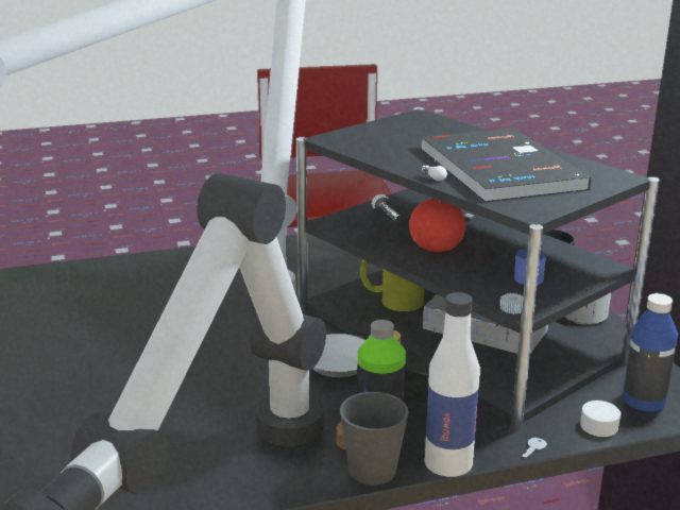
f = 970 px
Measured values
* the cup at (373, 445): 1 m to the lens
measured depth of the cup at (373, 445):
1 m
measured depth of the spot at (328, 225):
1.33 m
